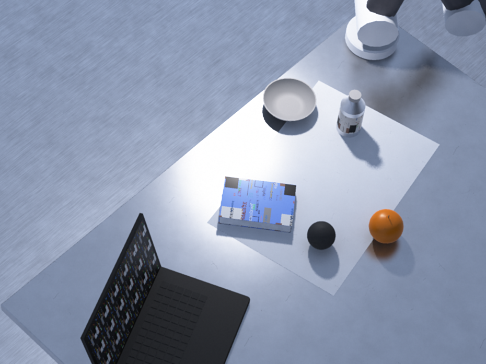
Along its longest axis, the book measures 0.17 m.
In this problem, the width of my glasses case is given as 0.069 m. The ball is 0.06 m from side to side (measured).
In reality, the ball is 0.06 m wide.
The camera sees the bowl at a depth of 3.45 m.
